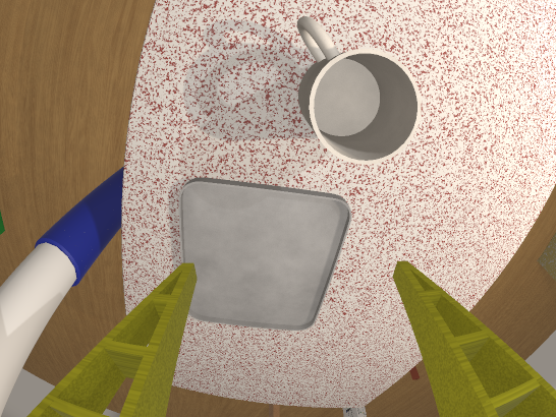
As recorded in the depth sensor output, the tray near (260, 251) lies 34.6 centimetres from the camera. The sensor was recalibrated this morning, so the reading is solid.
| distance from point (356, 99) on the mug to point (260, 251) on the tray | 21.4 centimetres |
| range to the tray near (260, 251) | 34.6 centimetres |
